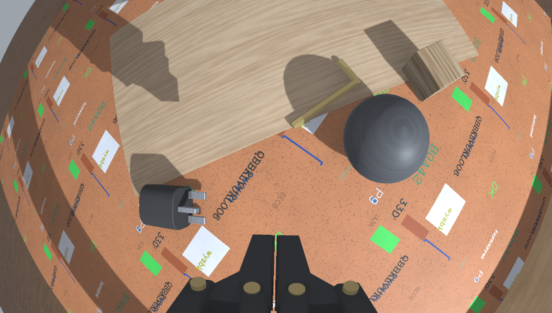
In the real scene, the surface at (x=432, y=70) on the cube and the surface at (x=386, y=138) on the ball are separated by 0.09 m, point to point.
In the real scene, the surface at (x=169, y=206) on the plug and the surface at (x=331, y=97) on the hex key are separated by 0.16 m, point to point.
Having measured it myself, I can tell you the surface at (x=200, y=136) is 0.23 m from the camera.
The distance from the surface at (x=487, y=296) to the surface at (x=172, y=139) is 0.42 m.
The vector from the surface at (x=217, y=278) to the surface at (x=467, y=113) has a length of 0.32 m.
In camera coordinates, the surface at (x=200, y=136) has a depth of 0.23 m.
